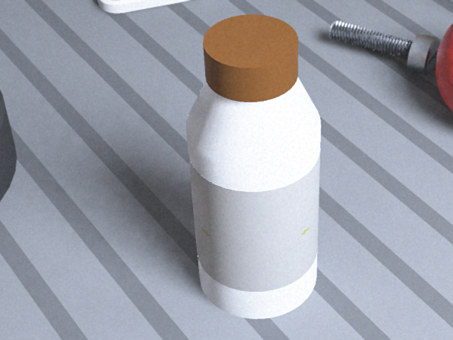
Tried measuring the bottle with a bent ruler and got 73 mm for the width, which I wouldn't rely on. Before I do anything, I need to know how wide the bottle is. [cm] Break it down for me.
Depth ≈ 32.8 cm
Endpoints: (189, 166), (319, 166)
Span in the image = 319 − 189 = 130 px
Focal length ≈ 970 px
Real span = depth × span in the image ÷ focal length = 32.8 × 130 ÷ 970 = 4.4 cm
